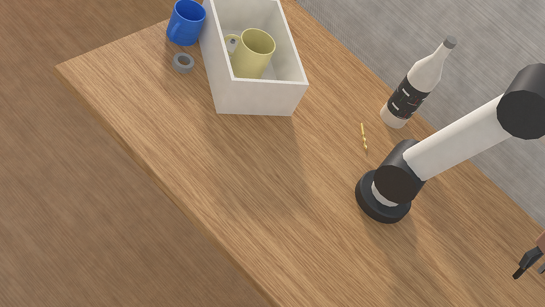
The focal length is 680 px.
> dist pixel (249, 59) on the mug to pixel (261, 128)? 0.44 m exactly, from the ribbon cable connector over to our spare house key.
~0.18 m
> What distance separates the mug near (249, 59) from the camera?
~1.67 m
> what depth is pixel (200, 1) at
~3.03 m
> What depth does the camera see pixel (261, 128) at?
~1.65 m
